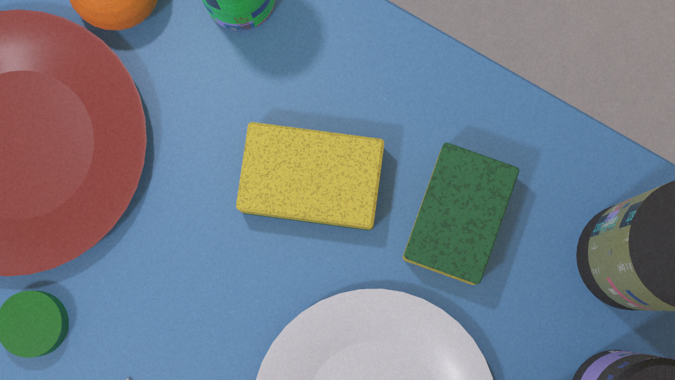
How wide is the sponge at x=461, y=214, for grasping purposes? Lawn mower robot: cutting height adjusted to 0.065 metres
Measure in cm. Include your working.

Depth ≈ 71.4 cm
Opposite edges: (422, 200), (499, 227)
Span in pixels = √((499 − 422)² + (227 − 200)²) = 82 px
Focal length ≈ 1040 px
True span = depth × span in pixels ÷ focal length = 71.4 × 82 ÷ 1040 = 5.6 cm
